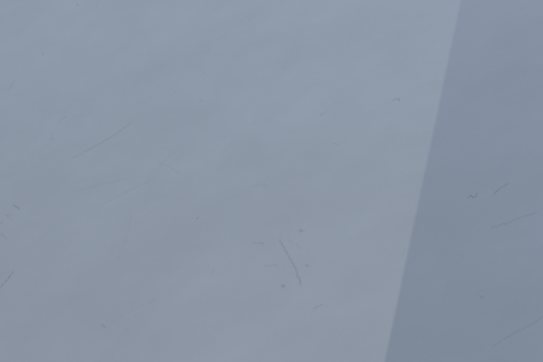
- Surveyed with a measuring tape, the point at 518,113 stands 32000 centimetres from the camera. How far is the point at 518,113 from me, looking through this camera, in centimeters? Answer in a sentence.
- About 119.4 centimetres, going by the photo. Is 32000 centimetres a typo?
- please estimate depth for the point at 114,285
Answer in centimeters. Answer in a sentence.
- It's 120.2 centimetres away.
